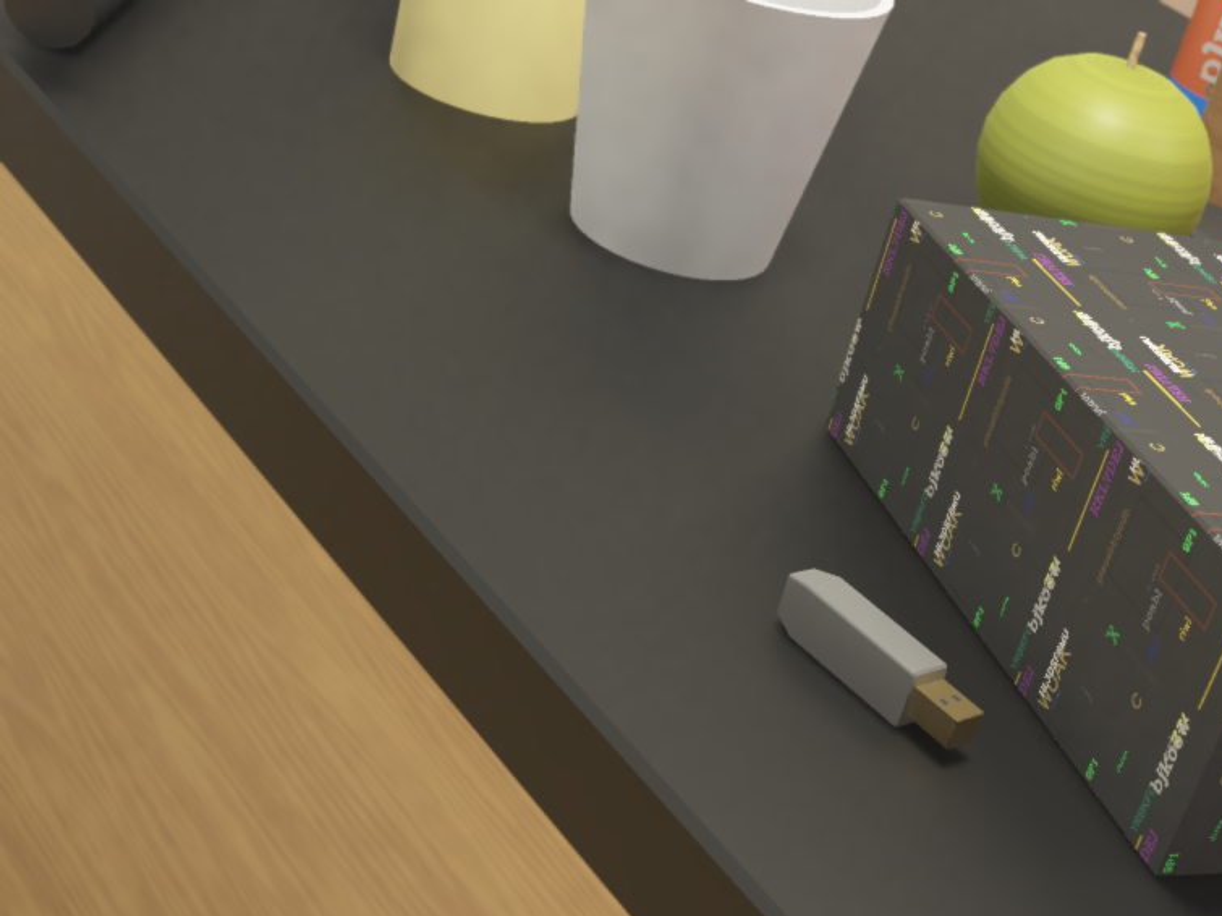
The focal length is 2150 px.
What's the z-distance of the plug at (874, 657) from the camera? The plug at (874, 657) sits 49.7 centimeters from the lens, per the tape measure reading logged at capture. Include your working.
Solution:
Distance ≈ 49.7 cm (as stated)
So the depth is 49.7 cm.
